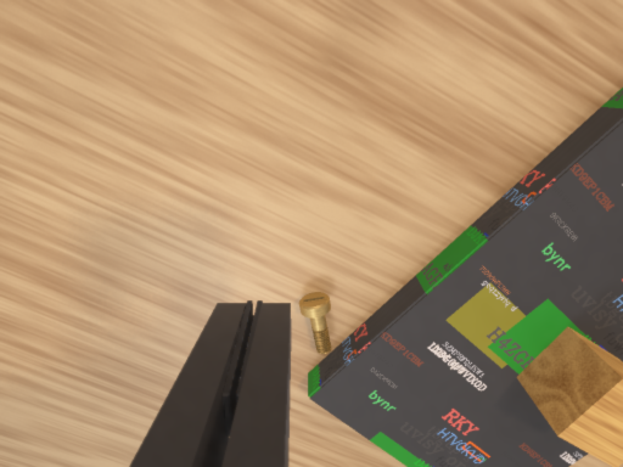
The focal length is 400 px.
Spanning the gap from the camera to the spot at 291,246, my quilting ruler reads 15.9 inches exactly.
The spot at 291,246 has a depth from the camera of 15.9 inches.
